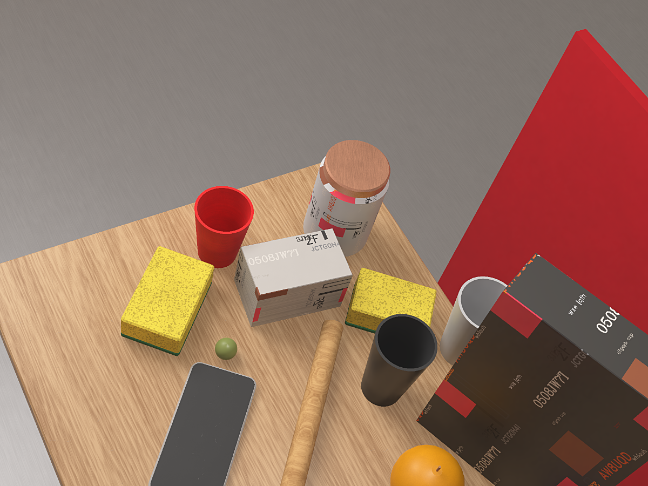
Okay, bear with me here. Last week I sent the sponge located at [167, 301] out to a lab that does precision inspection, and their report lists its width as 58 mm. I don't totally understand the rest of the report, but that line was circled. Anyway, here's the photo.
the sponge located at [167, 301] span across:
58 mm
